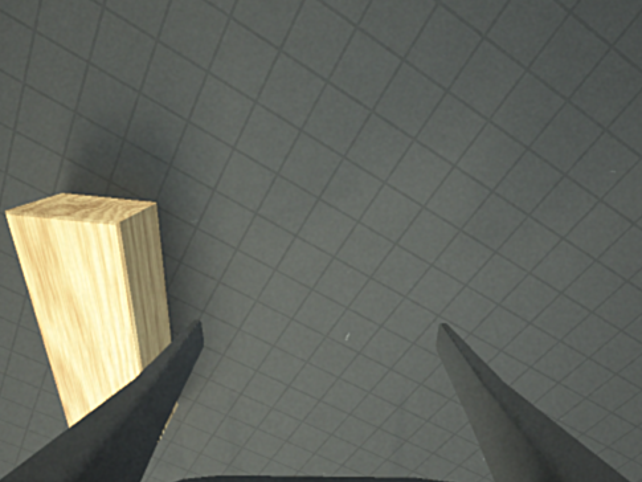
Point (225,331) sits 17.1 cm from the camera.
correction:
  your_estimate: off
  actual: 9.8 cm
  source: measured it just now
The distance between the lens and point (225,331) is 9.8 cm.
